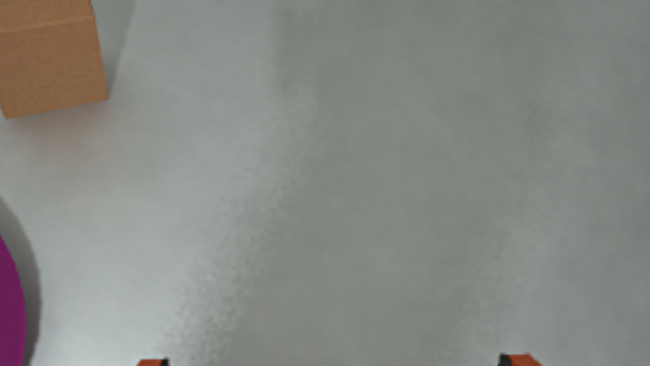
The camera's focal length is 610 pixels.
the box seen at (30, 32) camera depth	30.8 cm
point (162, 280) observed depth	36.4 cm
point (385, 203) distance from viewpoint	42.2 cm
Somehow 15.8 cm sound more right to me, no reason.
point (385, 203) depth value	42.2 cm
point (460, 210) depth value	43.6 cm
